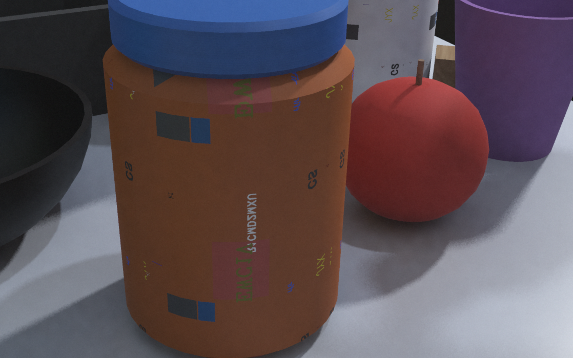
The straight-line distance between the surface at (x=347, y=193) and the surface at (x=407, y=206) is 4.8 centimeters.
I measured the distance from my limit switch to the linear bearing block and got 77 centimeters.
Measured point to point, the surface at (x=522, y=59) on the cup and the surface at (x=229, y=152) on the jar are 18.9 centimeters apart.
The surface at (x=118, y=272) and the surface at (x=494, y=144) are 19.3 centimeters apart.
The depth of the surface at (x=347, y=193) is 33.2 centimeters.
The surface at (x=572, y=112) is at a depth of 41.9 centimeters.
